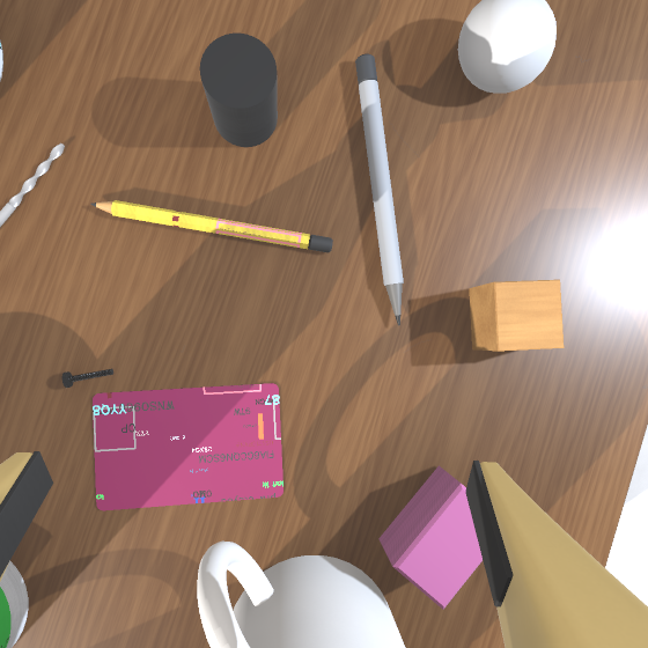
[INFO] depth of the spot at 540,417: 25.4 cm
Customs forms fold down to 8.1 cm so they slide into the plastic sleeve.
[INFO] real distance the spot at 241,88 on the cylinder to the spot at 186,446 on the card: 15.9 cm
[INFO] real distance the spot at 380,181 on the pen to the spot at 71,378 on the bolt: 16.9 cm
